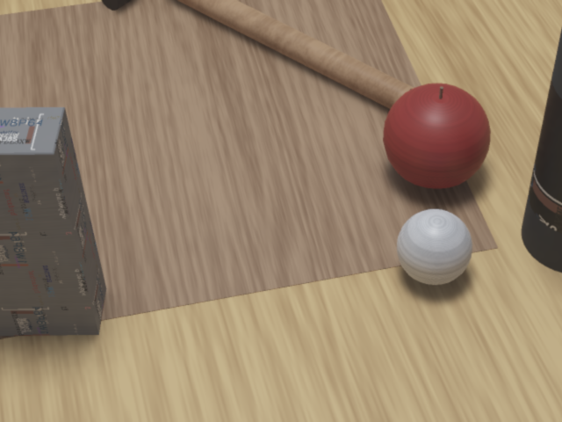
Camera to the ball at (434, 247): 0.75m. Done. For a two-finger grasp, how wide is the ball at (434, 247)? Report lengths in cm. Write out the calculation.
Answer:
Distance = 75.0 cm, as given
Opposite edges: (397, 247), (471, 247)
Span in the image = 471 - 397 = 74 px
Focal length ≈ 1060 px
Actual span = distance * span in the image / focal length = 75.0 * 74 / 1060 = 5.2 cm
